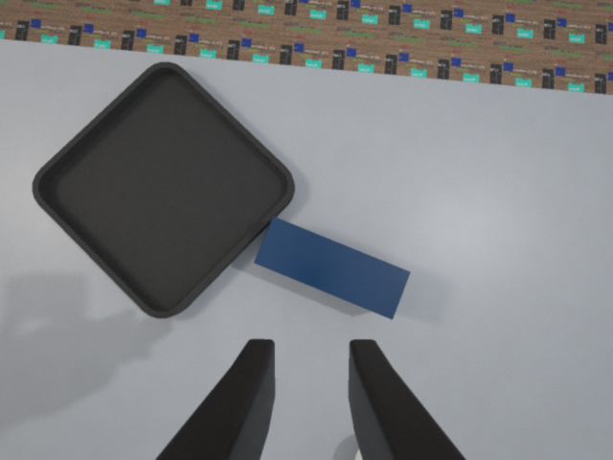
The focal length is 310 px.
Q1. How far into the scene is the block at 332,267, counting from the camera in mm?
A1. 313

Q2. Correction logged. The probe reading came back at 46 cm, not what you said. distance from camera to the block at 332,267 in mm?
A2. 460

